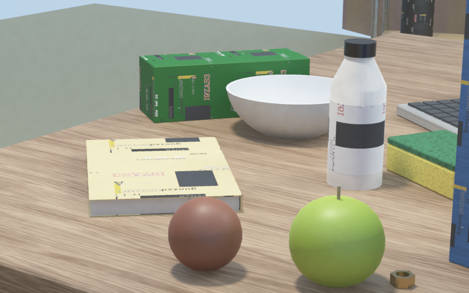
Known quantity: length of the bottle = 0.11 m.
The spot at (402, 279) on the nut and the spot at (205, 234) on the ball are 0.116 m apart.
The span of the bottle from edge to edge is 0.041 m.
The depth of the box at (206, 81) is 1.013 m.
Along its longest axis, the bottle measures 0.11 m.
